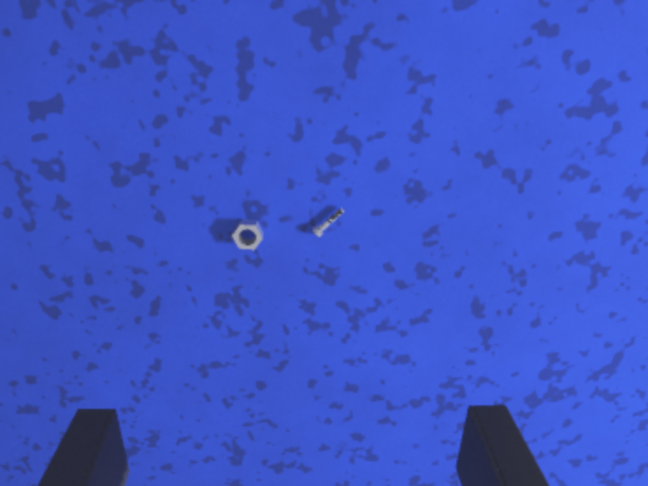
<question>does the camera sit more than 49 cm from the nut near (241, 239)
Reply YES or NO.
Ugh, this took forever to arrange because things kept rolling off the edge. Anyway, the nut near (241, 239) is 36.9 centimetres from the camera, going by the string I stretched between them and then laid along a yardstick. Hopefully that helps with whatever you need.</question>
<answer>NO</answer>
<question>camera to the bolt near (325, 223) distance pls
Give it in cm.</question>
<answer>36.6 cm</answer>
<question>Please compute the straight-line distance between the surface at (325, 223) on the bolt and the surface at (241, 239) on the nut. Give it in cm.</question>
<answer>5.7 cm</answer>
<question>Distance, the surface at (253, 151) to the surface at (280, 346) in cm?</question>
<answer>15.1 cm</answer>
